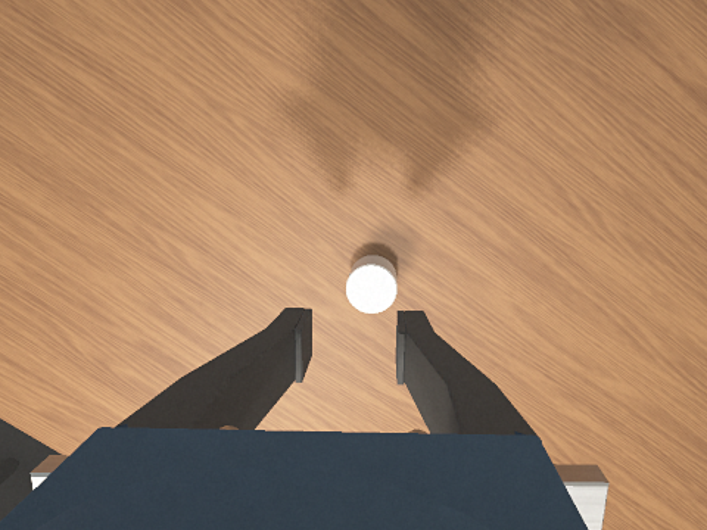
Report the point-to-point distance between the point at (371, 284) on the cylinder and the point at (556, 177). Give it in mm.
135 mm
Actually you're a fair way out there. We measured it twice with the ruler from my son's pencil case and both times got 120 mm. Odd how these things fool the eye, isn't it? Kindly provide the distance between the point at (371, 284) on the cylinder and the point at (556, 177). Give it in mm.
120 mm
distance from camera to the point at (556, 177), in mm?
250 mm
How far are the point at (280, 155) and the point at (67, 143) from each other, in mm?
118 mm
